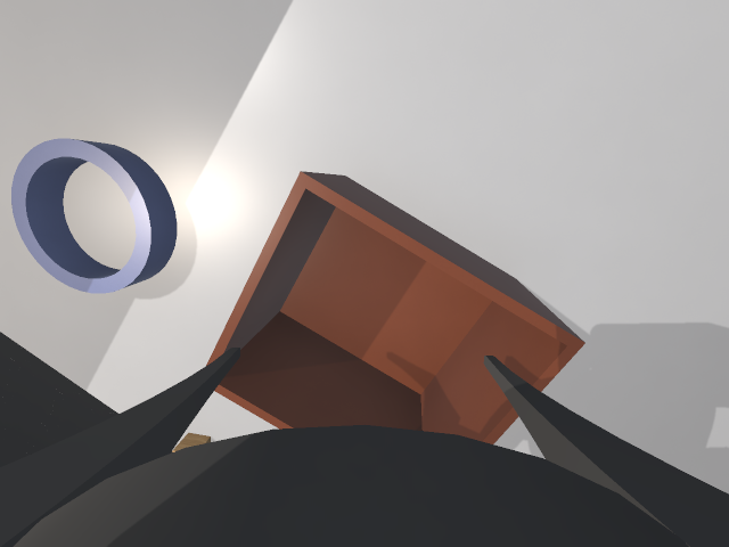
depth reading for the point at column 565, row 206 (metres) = 0.193
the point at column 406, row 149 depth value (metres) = 0.197
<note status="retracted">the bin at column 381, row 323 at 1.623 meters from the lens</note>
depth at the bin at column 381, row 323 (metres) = 0.224
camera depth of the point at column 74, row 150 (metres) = 0.199
